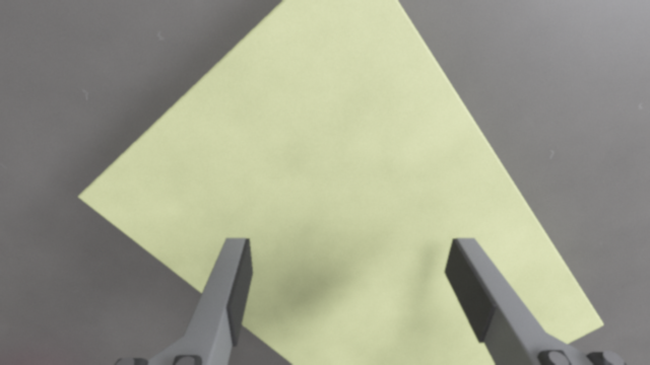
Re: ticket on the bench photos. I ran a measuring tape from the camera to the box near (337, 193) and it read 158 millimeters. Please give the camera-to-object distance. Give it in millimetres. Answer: 158 millimeters
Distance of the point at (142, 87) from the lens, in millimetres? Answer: roughly 164 millimeters
